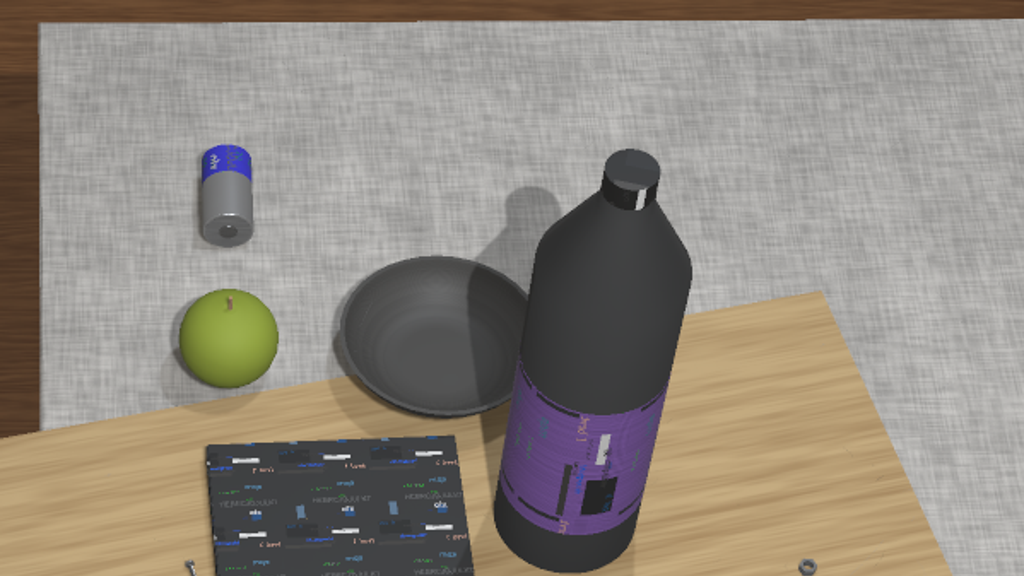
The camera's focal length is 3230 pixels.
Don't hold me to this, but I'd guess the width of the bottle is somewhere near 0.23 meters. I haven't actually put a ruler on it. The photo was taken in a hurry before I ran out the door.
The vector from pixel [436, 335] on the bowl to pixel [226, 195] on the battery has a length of 0.17 meters.
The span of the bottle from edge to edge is 0.09 meters.
